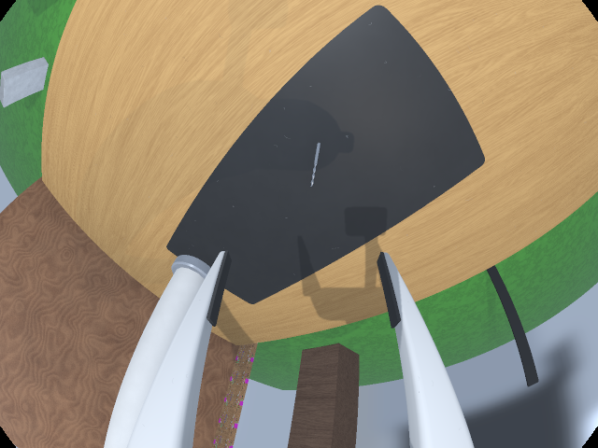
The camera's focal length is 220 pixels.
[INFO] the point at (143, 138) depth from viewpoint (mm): 232
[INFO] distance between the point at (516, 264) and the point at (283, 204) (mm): 2074
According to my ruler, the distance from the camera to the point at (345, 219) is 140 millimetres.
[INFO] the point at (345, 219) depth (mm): 140
